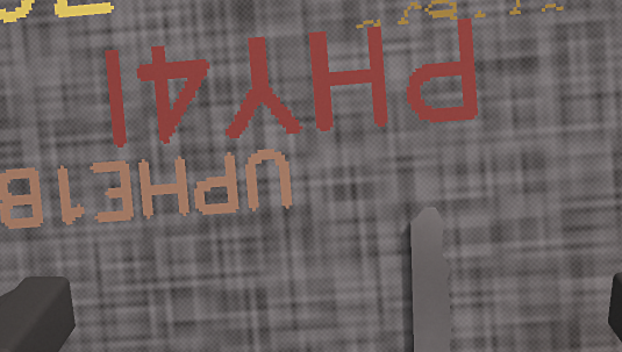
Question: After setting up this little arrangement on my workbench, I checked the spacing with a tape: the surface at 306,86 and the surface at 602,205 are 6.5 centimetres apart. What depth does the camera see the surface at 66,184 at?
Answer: approximately 15 centimetres

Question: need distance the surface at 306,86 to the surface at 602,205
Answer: 6.5 centimetres

